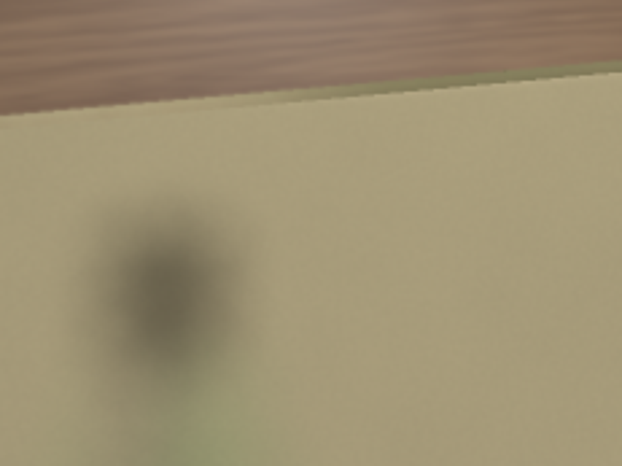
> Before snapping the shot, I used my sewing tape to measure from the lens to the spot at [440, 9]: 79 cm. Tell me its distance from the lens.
The camera is 79 cm from the spot at [440, 9].
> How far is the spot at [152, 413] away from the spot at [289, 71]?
Straight line: 68 cm.
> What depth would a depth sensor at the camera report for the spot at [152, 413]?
The camera is 11 cm from the spot at [152, 413].
